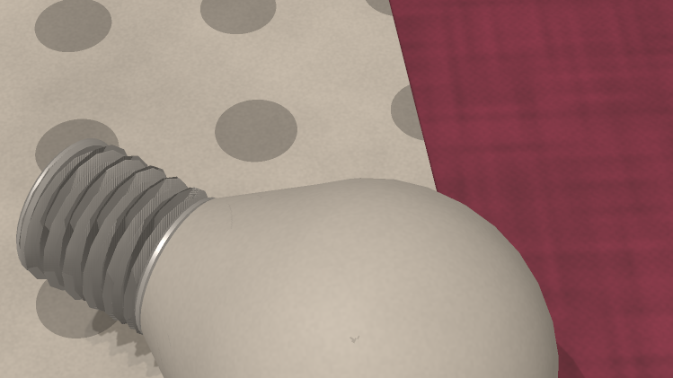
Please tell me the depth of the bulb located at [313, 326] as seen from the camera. approximately 17.3 cm
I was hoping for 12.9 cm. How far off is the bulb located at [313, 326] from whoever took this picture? approximately 17.3 cm
